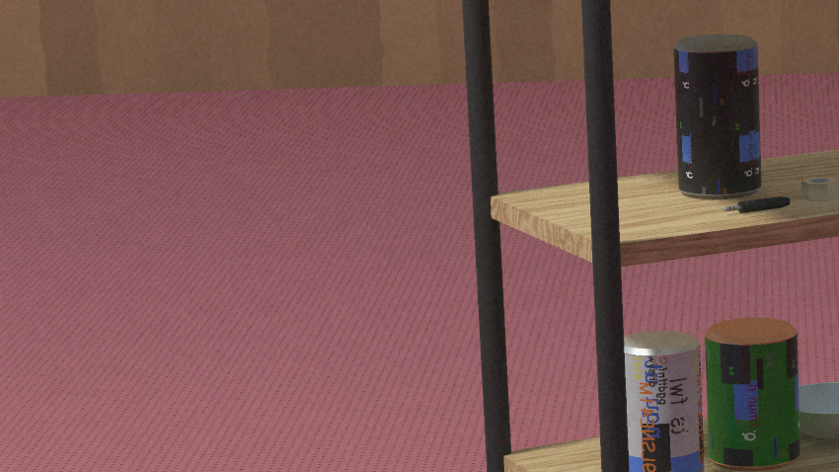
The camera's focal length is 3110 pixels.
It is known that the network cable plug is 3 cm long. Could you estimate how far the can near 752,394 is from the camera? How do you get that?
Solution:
Actual size ≈ 12.2 cm
Opposite edges: (750, 318), (754, 470)
Size in the image = √((754 - 750)² + (470 - 318)²) = 152 px
Depth = focal length × actual size / size in the image = 3110 × 12.2 / 152 = 249.6 cm
